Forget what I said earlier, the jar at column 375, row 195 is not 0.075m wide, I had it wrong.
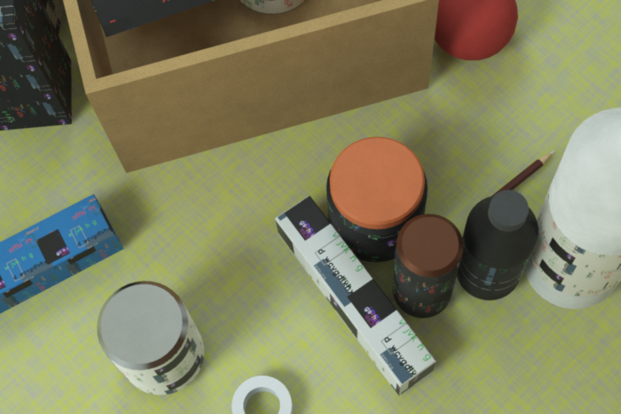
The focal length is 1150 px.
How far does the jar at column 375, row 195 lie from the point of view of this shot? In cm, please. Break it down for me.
True size ≈ 7.9 cm
Endpoints: (330, 168), (408, 219)
Size in the image = √((408 − 330)² + (219 − 168)²) = 93 px
Depth = focal length × true size ÷ size in the image = 1150 × 7.9 ÷ 93 = 97.7 cm
